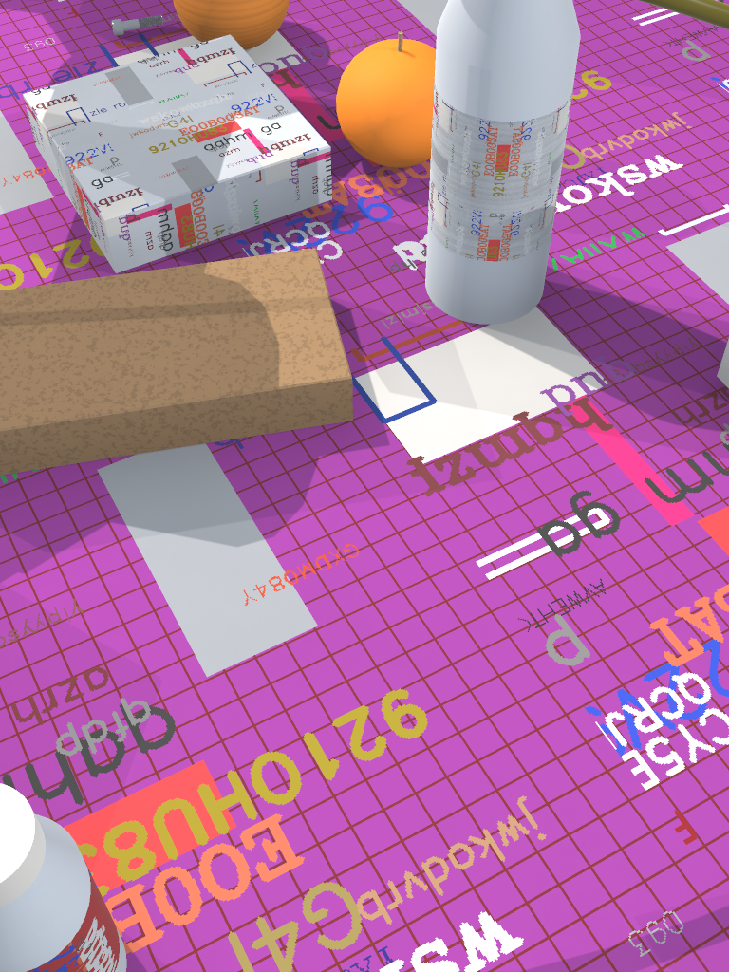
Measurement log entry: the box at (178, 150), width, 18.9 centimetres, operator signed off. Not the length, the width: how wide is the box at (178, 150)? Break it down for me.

Actual size ~ 18.9 cm, as given
So the width is 18.9 cm.
